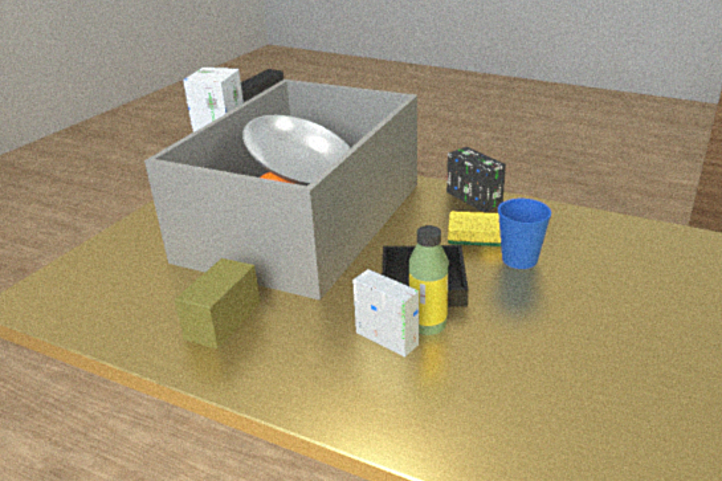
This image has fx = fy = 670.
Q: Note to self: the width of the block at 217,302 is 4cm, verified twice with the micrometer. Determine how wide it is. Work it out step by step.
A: Physical span ≈ 4.0 cm (from the question)
So the width is 4.0 cm.
